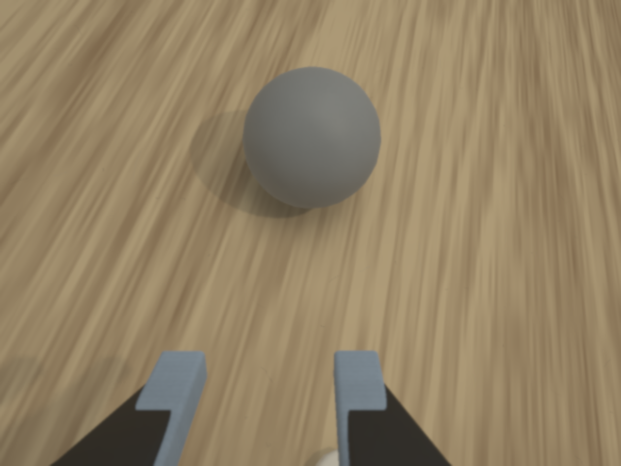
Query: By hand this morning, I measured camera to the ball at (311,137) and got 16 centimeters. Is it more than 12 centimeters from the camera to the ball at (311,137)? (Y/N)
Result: Y
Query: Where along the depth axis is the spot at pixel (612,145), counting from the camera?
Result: 28.1 centimeters
